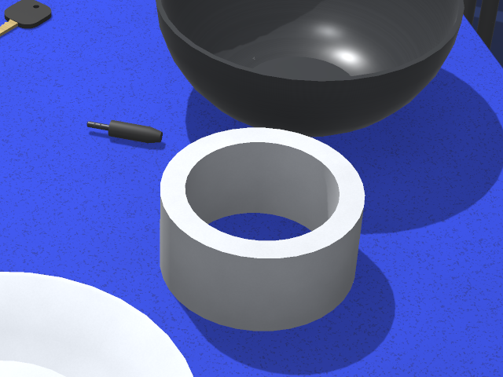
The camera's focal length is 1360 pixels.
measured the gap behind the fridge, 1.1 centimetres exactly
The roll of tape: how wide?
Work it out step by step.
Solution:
Distance from the camera ≈ 66.1 cm
Opposite edges: (160, 229), (360, 229)
Size in the image = 360 - 160 = 200 px
Physical size = distance from the camera × size in the image / focal length = 66.1 × 200 / 1360 = 9.7 cm
